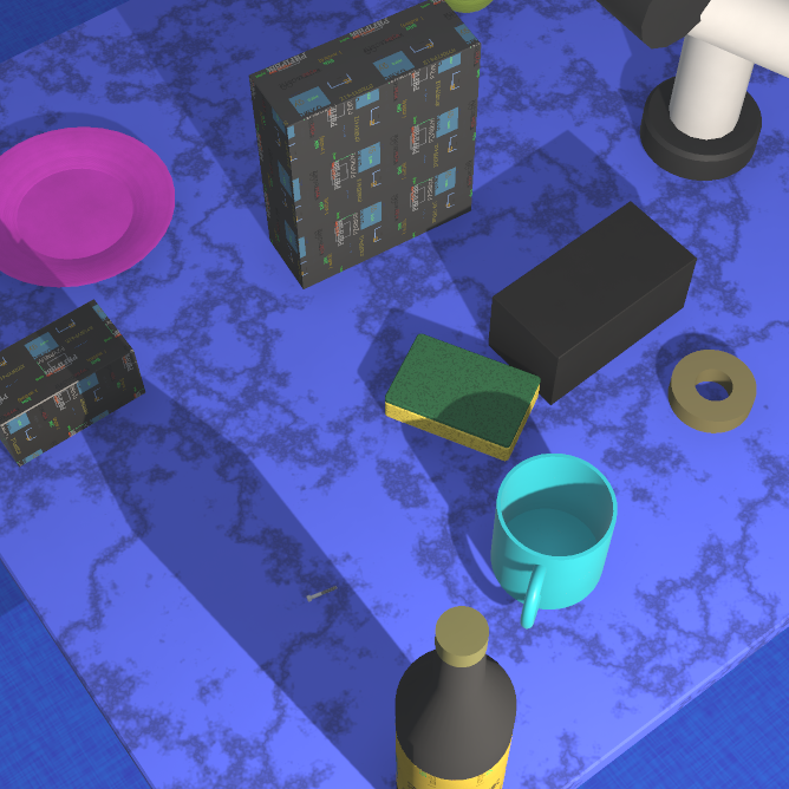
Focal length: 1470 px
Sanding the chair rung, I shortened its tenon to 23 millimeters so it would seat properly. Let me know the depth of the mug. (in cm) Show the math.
True size ≈ 8.7 cm
Edges: (492, 534), (607, 548)
Size in pixels = √((607 - 492)² + (548 - 534)²) = 116 px
Distance = focal length · true size / size in pixels = 1470 · 8.7 / 116 = 110.2 cm
